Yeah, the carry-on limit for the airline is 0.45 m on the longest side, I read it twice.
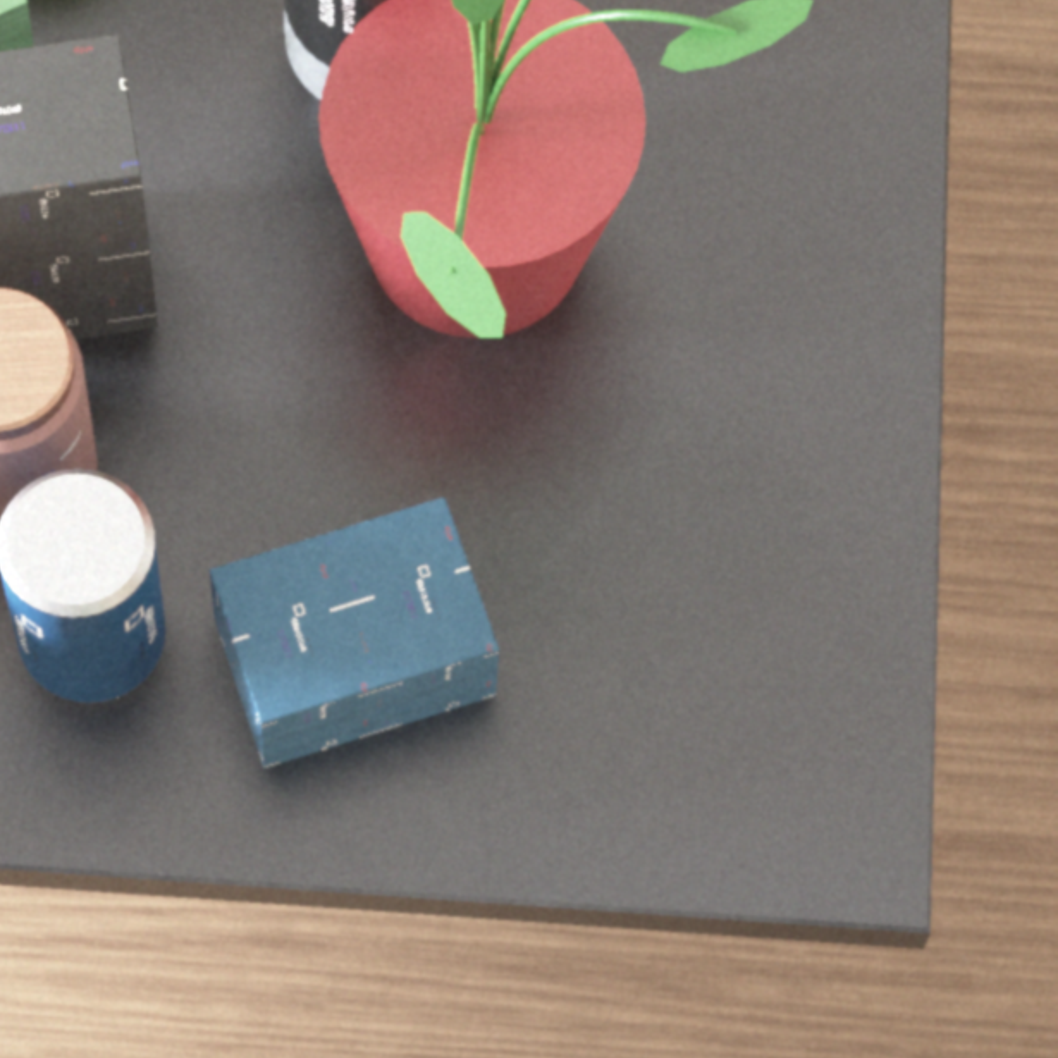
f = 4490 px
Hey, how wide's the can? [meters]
0.06
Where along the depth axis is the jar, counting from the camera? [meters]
1.89
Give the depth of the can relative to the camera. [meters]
1.87
